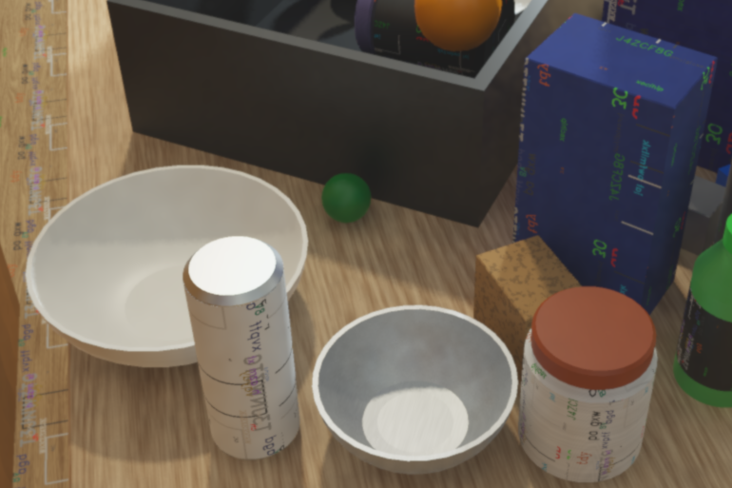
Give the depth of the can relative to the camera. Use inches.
23.5 inches

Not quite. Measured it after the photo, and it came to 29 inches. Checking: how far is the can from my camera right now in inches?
29 inches

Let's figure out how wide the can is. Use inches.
2.5 inches

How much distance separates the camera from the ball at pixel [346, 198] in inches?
39 inches

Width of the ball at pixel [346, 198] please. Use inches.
1.7 inches

